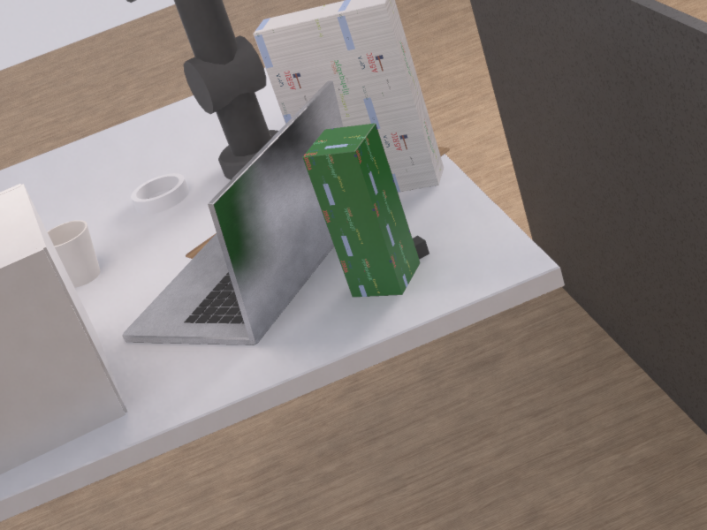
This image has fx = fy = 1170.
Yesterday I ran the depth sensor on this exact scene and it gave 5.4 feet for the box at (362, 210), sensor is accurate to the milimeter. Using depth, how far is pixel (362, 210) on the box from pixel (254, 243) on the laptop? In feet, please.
0.5 feet.
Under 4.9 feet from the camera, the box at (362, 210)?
No.
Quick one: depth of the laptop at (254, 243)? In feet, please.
5.5 feet.
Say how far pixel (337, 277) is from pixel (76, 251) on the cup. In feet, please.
1.7 feet.
